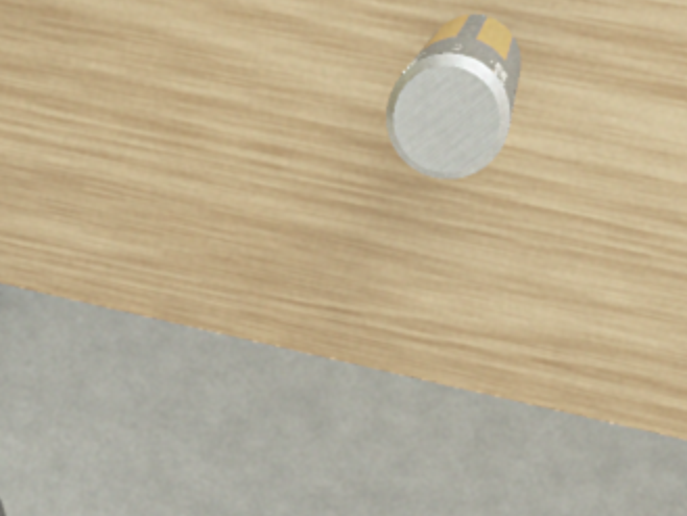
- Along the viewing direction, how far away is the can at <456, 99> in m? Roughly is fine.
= 0.38
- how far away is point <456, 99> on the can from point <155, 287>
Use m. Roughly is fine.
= 0.3
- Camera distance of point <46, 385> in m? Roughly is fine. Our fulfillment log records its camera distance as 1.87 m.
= 1.87
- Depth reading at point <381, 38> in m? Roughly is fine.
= 0.51
